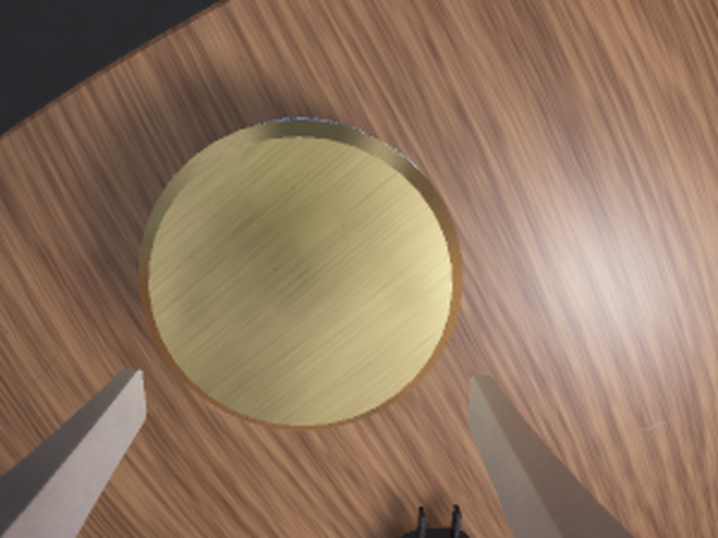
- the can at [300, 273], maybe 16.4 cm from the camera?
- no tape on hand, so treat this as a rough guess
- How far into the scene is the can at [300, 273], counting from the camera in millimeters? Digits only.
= 146
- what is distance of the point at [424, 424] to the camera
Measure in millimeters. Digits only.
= 200
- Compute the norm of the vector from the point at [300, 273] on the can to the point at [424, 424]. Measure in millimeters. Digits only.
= 84
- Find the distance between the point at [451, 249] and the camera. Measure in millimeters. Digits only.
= 148
